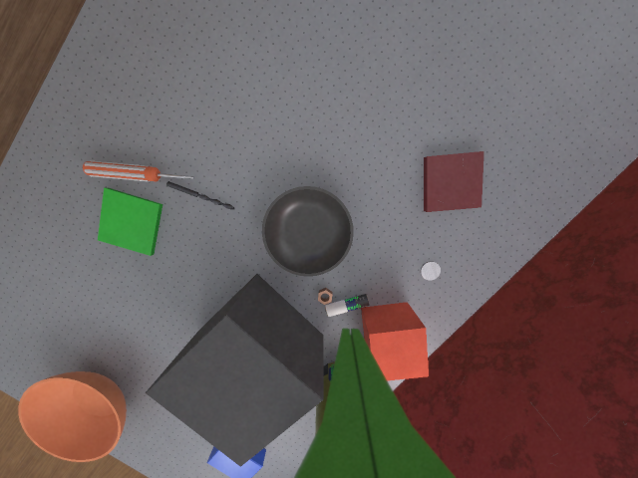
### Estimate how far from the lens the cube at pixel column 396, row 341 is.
250mm

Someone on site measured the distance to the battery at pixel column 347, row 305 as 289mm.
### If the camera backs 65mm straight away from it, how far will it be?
354mm

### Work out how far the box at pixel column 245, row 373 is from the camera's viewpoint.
212mm

